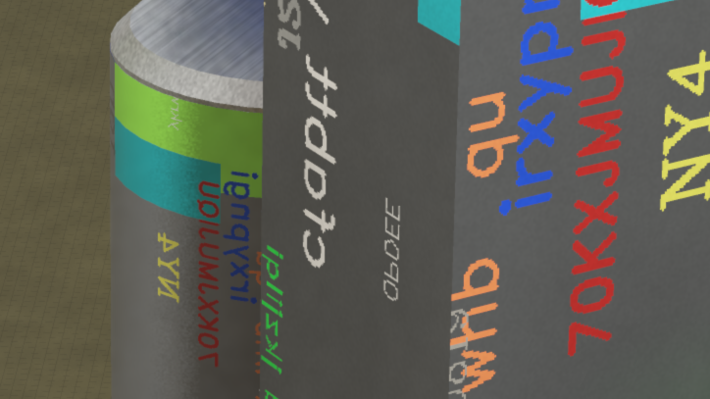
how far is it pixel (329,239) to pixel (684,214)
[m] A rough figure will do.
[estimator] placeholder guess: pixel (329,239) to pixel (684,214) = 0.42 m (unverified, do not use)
0.06

